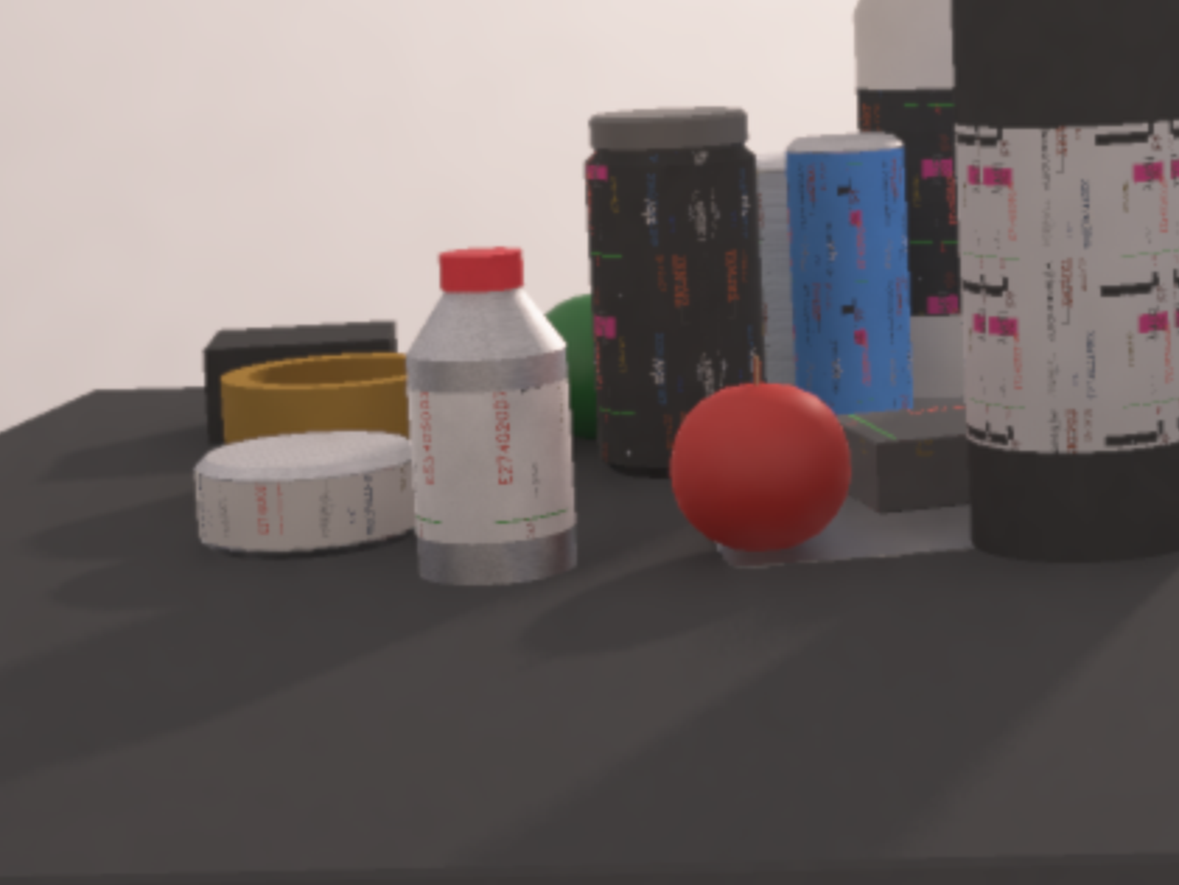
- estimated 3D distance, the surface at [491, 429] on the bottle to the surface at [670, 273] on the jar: 190 millimetres
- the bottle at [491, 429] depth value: 1026 millimetres
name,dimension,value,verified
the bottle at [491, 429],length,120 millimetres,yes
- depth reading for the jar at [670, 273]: 1205 millimetres
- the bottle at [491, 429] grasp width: 55 millimetres
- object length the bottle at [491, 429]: 120 millimetres
